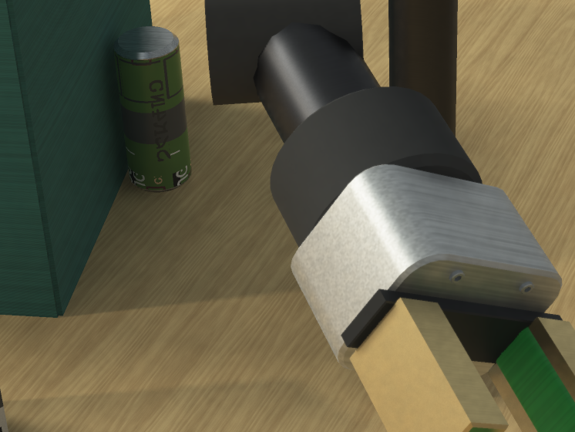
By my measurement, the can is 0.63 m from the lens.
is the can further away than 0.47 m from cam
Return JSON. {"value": true}
